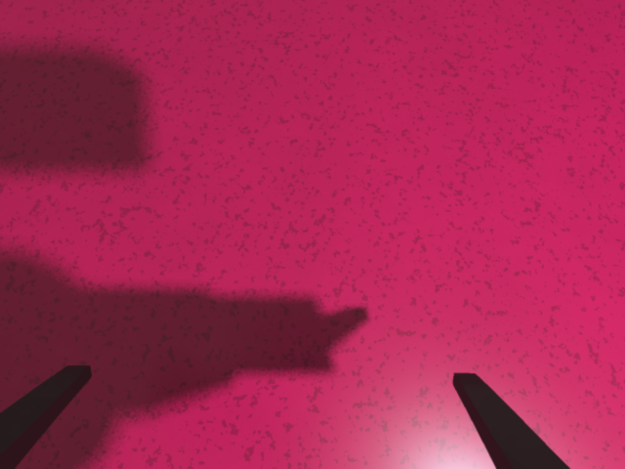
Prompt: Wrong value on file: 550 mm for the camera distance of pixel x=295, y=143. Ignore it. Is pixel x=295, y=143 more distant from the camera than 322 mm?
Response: No.

